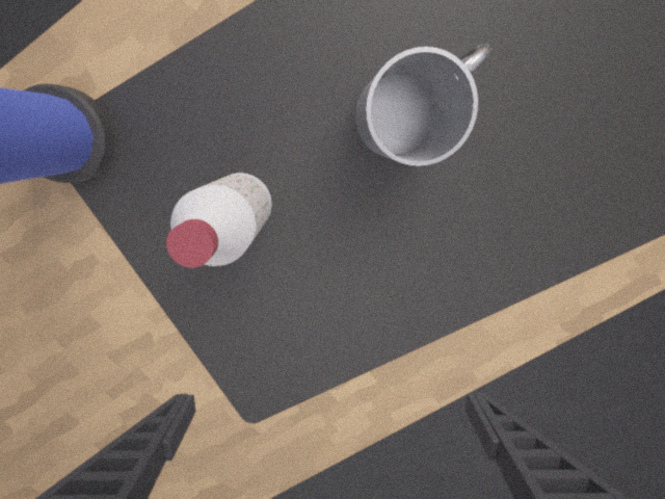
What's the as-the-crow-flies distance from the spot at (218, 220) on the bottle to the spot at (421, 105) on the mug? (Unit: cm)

22.9 centimeters

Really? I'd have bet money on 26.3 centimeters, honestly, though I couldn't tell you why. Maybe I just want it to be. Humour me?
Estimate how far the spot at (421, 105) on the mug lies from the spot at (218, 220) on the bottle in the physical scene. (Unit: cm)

22.9 centimeters

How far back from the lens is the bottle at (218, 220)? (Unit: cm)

26.8 centimeters

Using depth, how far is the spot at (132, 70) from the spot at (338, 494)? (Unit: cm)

141.3 centimeters

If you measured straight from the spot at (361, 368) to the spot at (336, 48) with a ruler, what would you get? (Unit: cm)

34.8 centimeters

